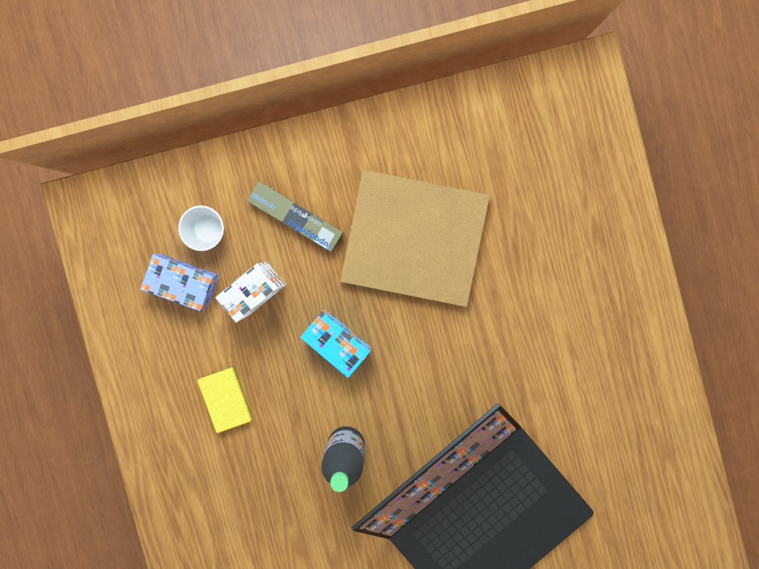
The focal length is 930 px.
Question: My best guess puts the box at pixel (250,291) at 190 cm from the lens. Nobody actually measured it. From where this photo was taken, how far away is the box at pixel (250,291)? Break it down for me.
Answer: Real span ≈ 6.3 cm
Edge pixels: (240, 278), (261, 304)
Span in the image = √((261 − 240)² + (304 − 278)²) = 33 px
Depth = focal length × real span / span in the image = 930 × 6.3 / 33 = 177.5 cm
